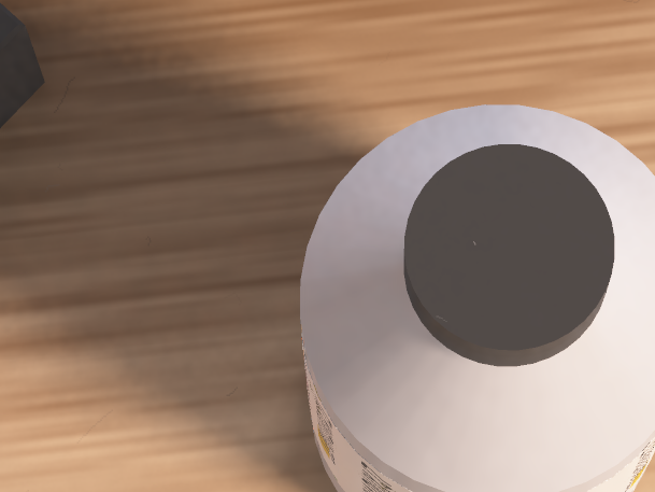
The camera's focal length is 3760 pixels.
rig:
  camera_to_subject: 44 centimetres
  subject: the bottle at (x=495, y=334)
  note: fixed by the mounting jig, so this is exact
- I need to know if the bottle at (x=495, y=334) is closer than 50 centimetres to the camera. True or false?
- True
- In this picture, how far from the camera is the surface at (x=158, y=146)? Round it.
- ~55 centimetres
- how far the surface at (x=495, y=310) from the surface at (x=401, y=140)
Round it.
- ~4 centimetres
